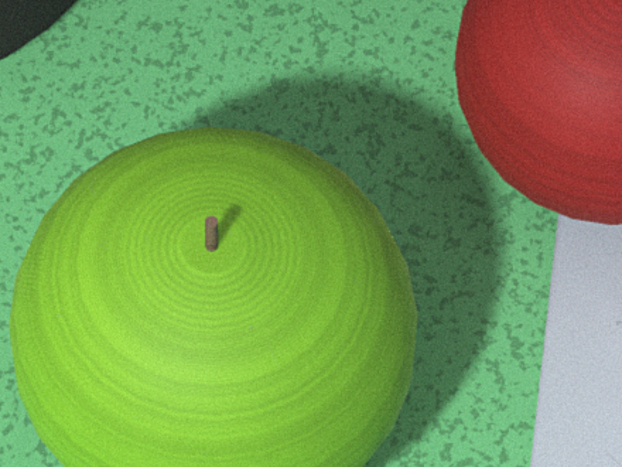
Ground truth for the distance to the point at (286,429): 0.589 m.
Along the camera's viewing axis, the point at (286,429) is 0.589 m out.
